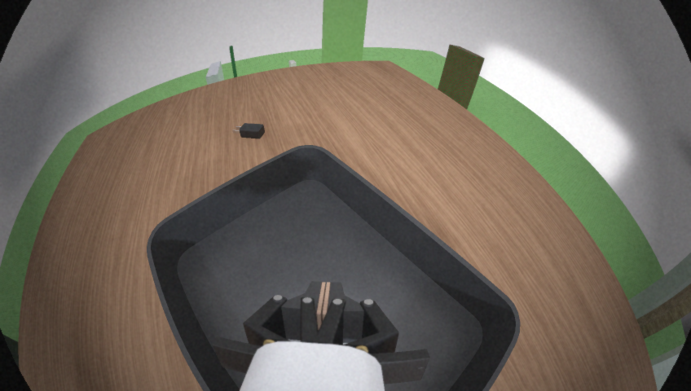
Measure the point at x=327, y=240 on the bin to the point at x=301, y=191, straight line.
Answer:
A string stretched from the point at x=327, y=240 on the bin to the point at x=301, y=191 would measure 82 mm.
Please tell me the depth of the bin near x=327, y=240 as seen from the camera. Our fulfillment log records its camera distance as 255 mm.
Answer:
The distance from the camera to the bin near x=327, y=240 is 255 mm.
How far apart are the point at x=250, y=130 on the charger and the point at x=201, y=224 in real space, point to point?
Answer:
From the point at x=250, y=130 on the charger to the point at x=201, y=224 it is 200 mm.
